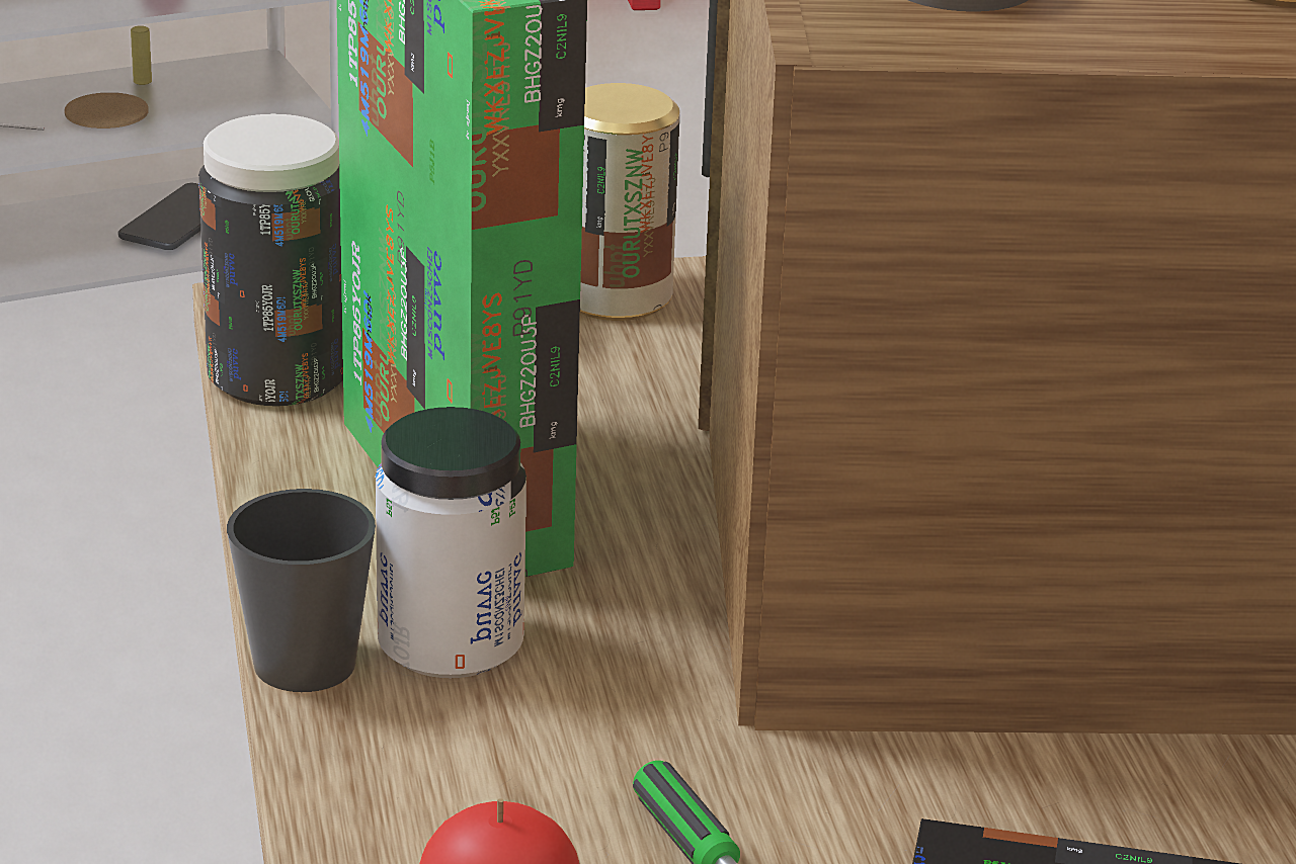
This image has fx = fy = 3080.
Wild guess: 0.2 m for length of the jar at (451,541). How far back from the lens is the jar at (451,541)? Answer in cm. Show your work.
Real size ~ 12.5 cm
Opposite edges: (451, 407), (451, 677)
Apparent size = 677 - 407 = 270 px
Depth = focal length * real size / apparent size = 3080 * 12.5 / 270 = 142.6 cm
